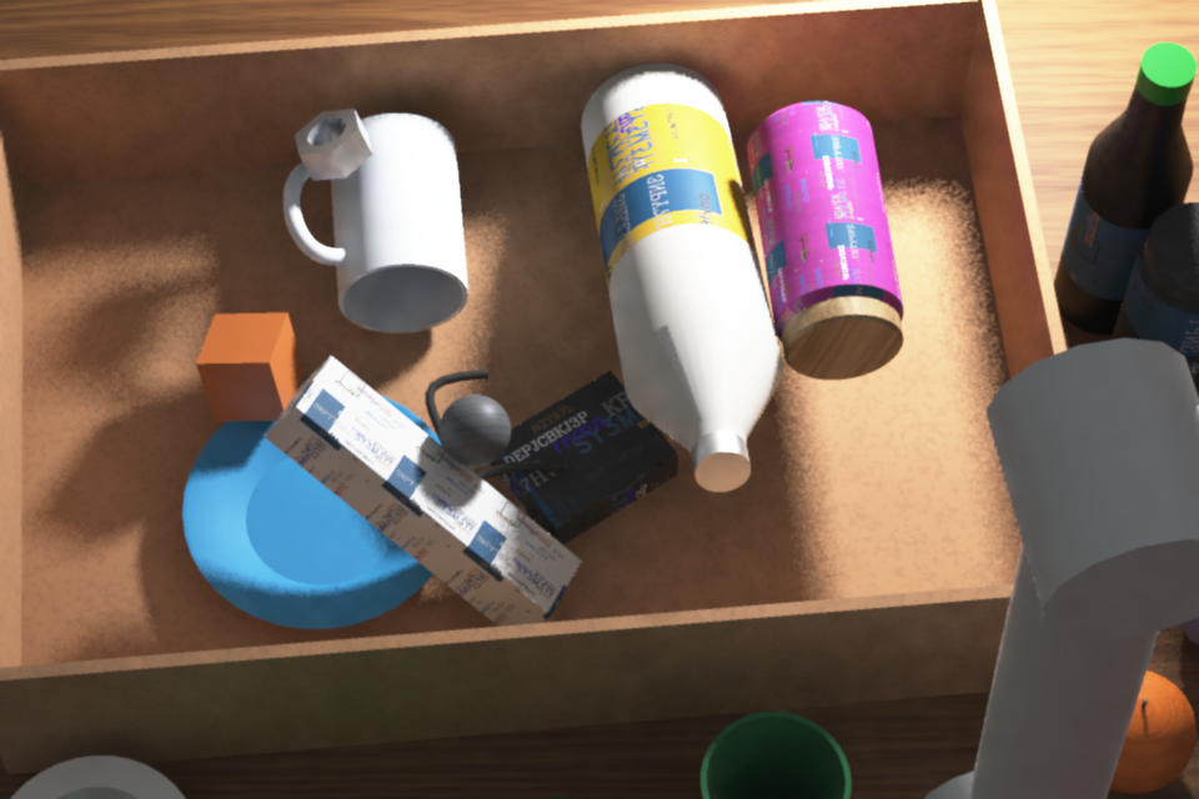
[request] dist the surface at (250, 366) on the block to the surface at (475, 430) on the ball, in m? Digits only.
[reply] 0.15
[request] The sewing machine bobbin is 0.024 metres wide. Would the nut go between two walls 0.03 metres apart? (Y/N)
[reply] N.
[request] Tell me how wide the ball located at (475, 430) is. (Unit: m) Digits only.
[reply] 0.04
